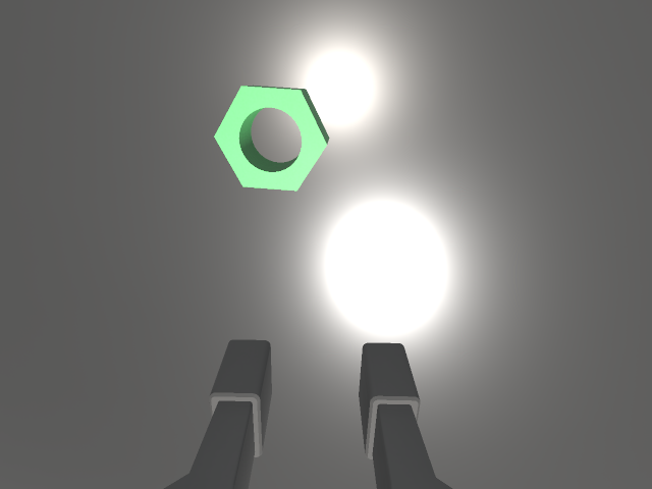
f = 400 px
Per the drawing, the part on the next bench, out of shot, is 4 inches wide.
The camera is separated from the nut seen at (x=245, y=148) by 5.3 inches.
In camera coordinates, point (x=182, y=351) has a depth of 7.3 inches.
